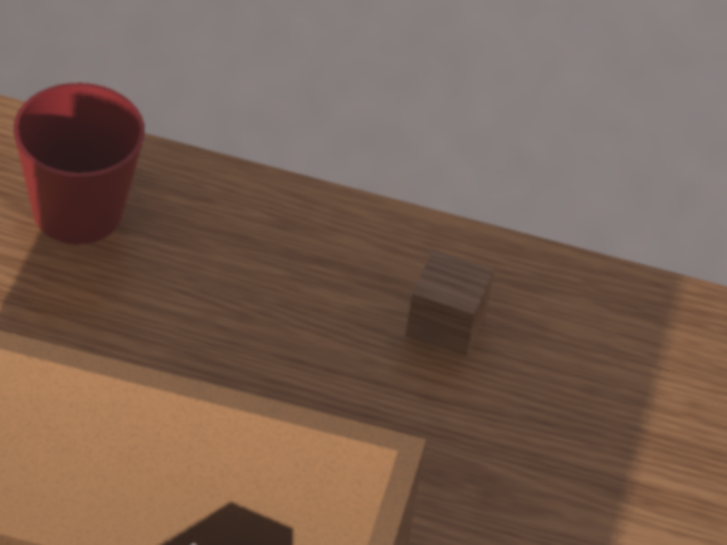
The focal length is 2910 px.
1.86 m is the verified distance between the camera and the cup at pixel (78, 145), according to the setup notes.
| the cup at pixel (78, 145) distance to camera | 1.86 m |
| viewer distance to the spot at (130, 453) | 1.59 m |
